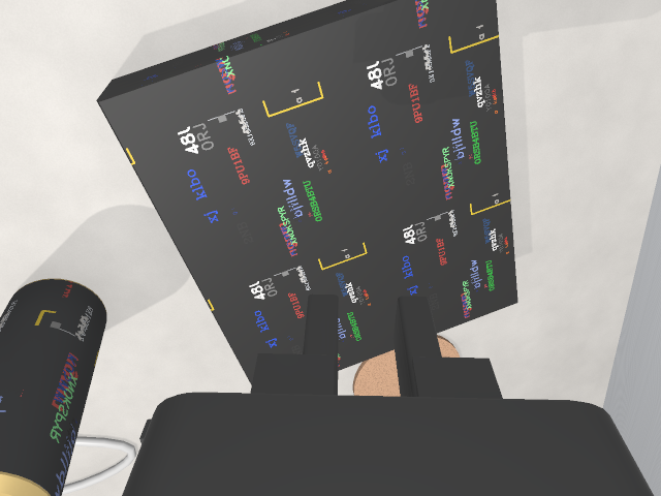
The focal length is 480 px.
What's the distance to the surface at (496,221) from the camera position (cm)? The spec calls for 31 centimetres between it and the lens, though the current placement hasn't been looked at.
Roughly 27.9 centimetres.
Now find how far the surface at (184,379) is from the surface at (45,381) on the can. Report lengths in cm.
Roughly 13.1 centimetres.
